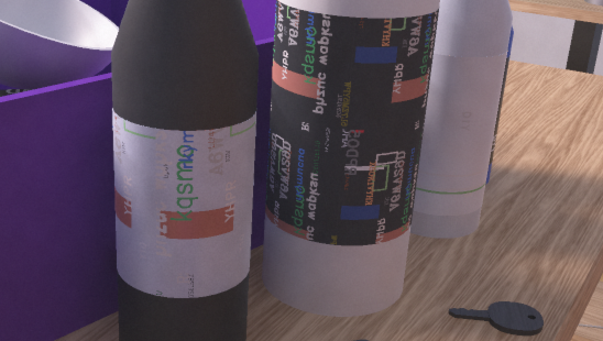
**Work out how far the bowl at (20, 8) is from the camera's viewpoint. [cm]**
54.1

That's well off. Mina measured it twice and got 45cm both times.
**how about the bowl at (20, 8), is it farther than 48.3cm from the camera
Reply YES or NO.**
NO.

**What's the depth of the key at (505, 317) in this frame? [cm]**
35.5

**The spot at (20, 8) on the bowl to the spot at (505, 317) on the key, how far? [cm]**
29.6

